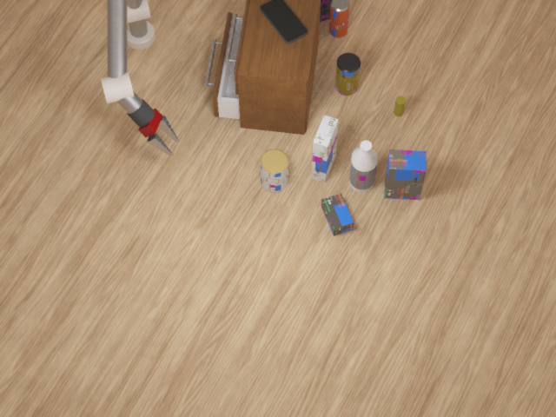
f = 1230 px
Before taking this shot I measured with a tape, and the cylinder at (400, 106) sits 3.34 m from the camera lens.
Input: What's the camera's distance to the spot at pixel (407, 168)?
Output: 3.13 m.
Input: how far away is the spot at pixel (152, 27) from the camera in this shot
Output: 3.49 m.
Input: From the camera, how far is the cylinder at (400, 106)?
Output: 3.34 m.
